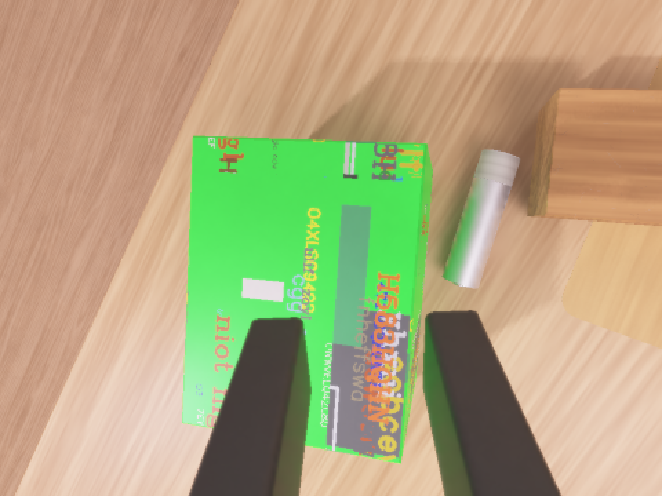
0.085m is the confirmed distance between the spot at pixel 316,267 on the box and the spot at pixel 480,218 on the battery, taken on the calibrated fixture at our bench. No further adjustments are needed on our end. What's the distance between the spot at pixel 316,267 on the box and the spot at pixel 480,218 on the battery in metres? It comes to 0.085m.
